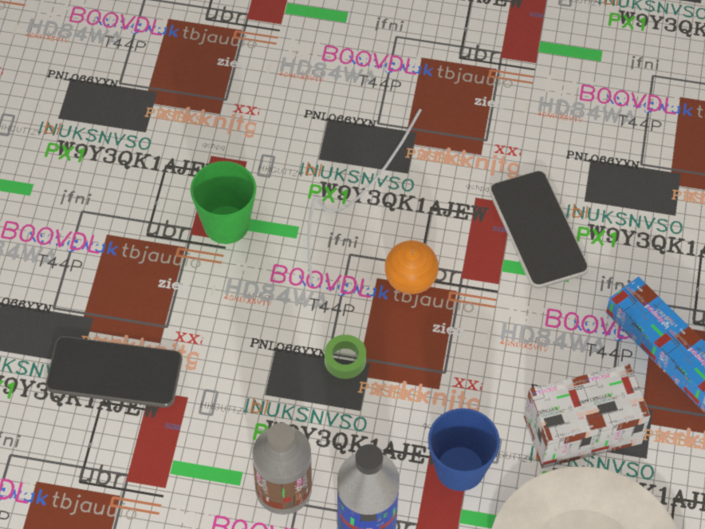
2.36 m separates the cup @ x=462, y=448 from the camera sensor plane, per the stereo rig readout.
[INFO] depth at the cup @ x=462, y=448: 2.36 m
